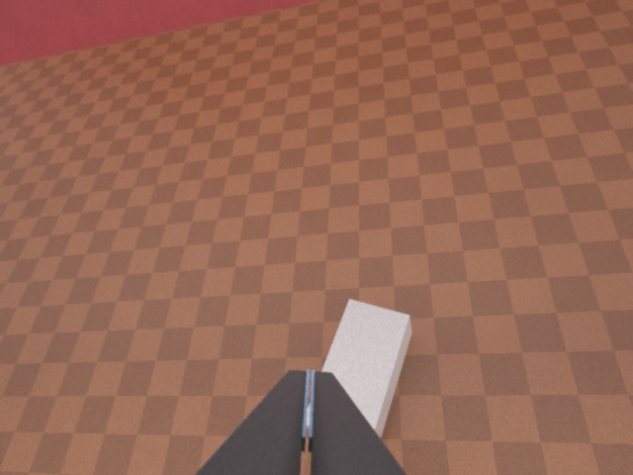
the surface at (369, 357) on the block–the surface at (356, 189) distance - 116 mm.
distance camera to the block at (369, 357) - 190 mm.
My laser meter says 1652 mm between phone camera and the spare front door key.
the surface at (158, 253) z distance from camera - 279 mm.
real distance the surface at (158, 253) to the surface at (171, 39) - 258 mm.
